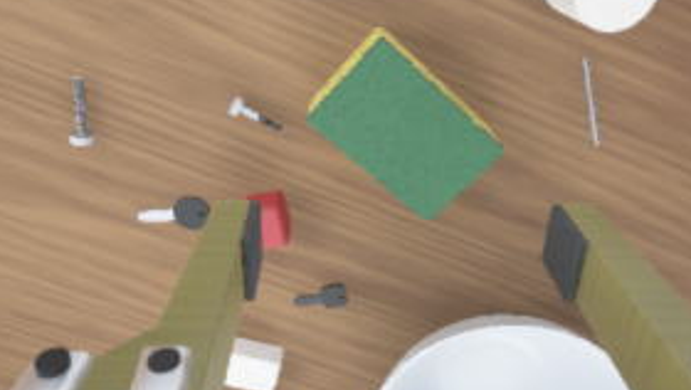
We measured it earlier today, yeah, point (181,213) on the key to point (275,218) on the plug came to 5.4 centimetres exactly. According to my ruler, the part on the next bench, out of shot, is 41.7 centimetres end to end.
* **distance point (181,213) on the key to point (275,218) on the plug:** 5.4 centimetres
